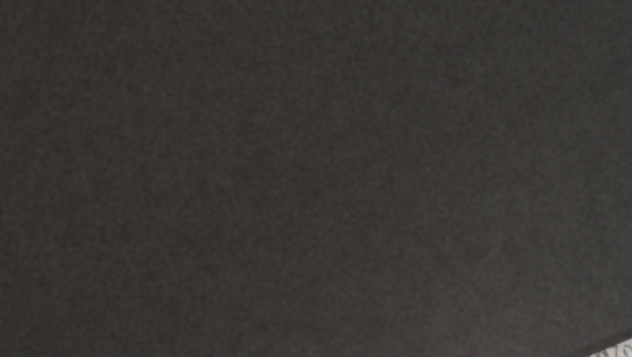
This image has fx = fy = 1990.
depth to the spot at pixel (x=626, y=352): 0.712 meters
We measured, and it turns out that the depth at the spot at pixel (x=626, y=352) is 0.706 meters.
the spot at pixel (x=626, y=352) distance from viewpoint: 0.706 meters
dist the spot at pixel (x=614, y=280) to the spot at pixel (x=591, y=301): 0.009 meters
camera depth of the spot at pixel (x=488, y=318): 0.469 meters
